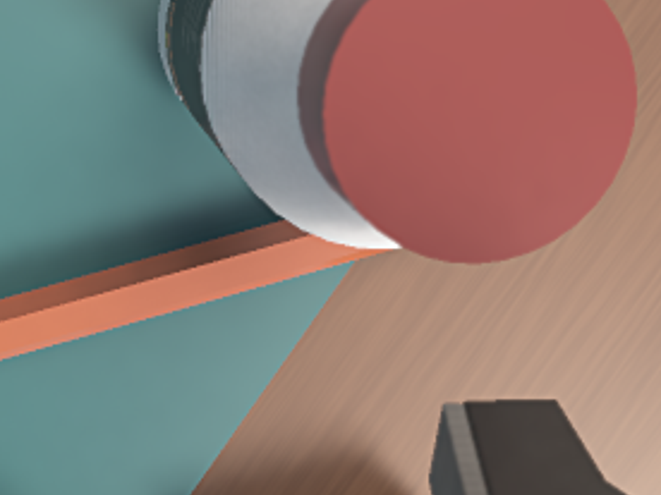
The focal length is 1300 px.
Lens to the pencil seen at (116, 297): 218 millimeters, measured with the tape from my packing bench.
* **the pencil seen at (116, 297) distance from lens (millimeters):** 218
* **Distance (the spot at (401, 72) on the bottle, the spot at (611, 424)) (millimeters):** 151
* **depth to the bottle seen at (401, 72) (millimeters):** 121
